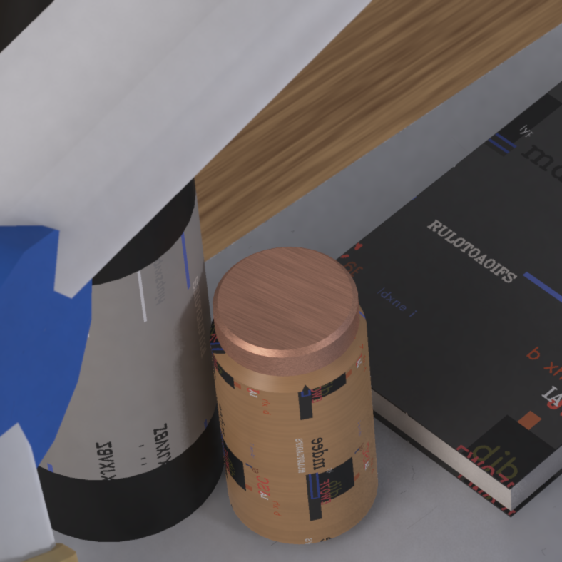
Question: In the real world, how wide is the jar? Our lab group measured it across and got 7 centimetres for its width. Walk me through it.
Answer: Physical size ≈ 7.0 cm (as stated)
So the width is 7.0 cm.
